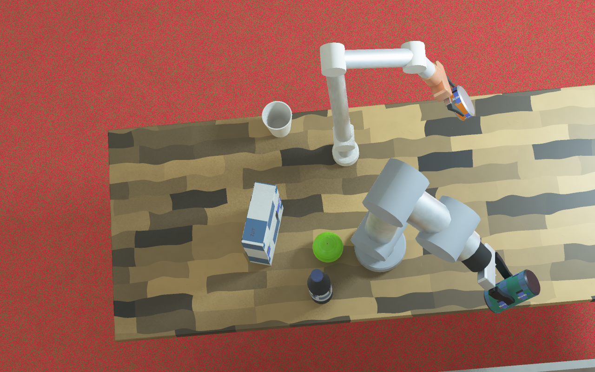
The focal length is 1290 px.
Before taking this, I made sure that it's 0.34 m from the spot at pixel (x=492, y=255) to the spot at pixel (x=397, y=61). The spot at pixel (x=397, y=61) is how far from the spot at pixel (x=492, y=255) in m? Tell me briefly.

Straight line: 0.34 m.

